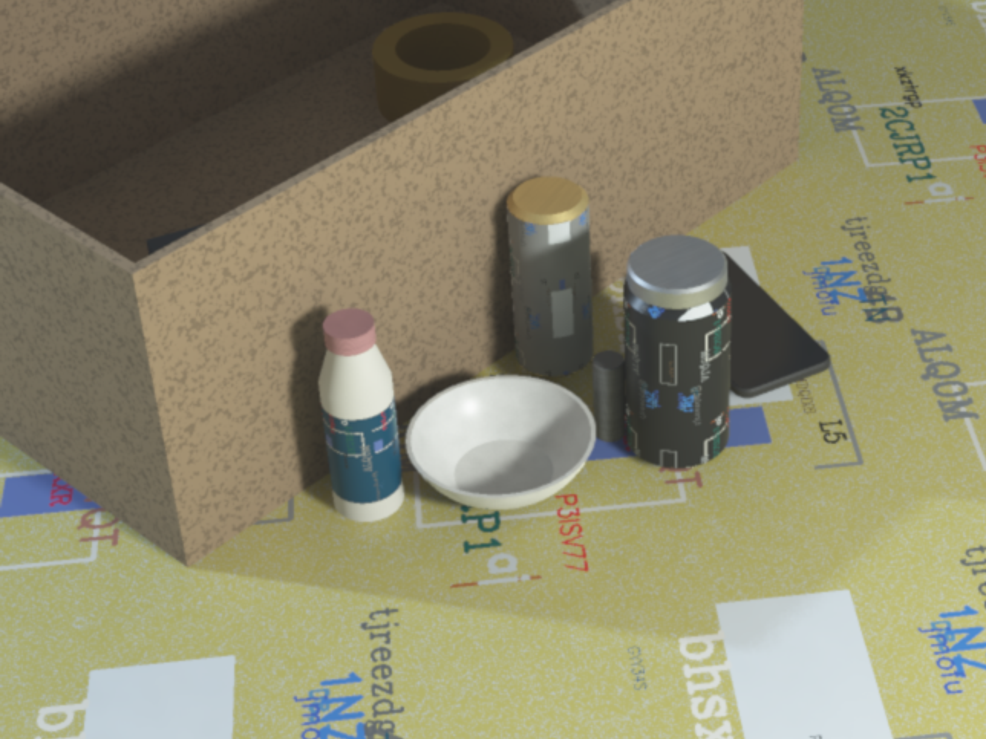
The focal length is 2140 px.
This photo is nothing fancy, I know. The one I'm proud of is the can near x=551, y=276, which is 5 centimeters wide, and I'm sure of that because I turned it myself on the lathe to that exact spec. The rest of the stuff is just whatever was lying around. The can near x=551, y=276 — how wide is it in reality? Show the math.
Physical size ≈ 5.0 cm (your figure)
No estimate is needed, so the answer is 5.0 cm.
